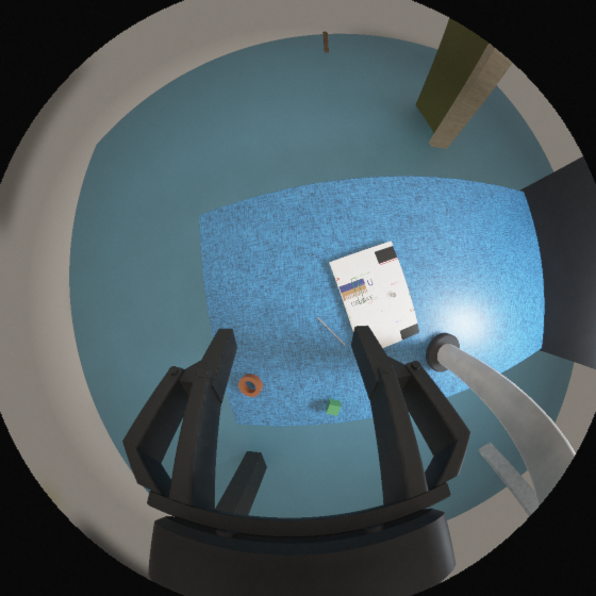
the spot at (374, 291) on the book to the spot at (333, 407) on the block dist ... 10 inches.
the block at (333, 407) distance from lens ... 15 inches.
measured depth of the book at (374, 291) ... 15 inches.
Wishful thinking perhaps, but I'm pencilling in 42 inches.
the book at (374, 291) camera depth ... 15 inches.
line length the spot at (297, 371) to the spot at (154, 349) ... 73 inches.
